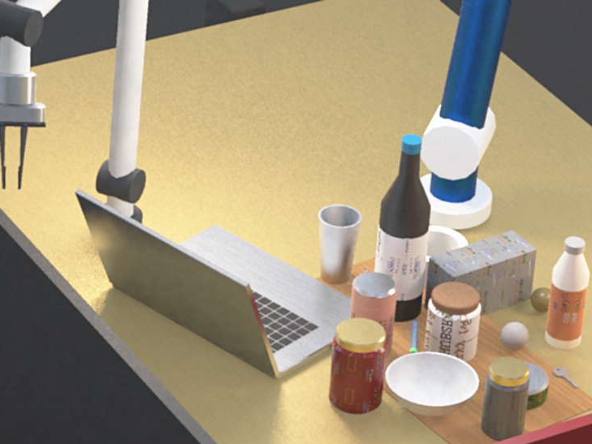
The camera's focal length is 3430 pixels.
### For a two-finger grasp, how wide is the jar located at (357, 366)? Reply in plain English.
The jar located at (357, 366): about 0.08 m.

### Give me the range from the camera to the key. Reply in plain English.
Roughly 5.12 m.

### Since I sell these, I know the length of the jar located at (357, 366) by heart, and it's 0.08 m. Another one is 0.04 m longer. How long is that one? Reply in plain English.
Going by the figure you gave, it's 0.12 m.

